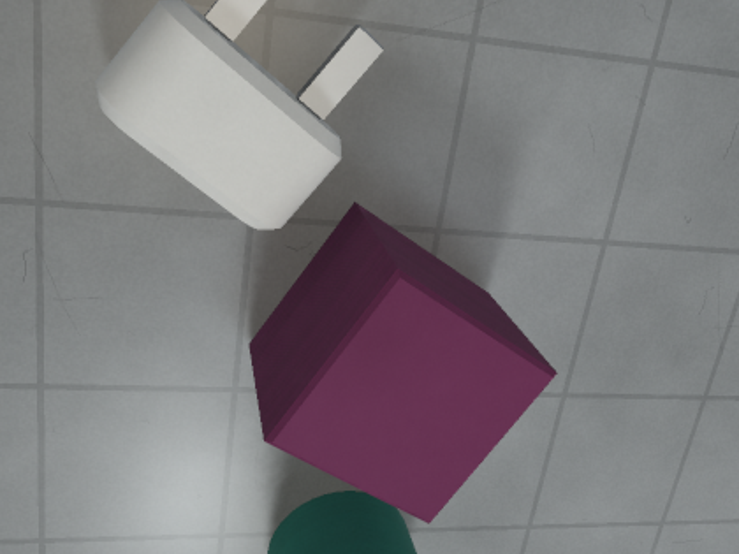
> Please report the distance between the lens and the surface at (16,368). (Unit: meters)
Roughly 0.171 meters.
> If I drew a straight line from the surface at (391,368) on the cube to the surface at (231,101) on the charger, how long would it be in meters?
Roughly 0.055 meters.
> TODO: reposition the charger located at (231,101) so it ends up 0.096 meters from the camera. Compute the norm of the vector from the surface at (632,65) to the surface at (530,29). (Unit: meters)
Roughly 0.026 meters.
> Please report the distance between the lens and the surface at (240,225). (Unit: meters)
Roughly 0.169 meters.
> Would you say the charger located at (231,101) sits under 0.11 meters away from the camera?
No.
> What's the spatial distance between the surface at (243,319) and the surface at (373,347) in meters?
Roughly 0.047 meters.
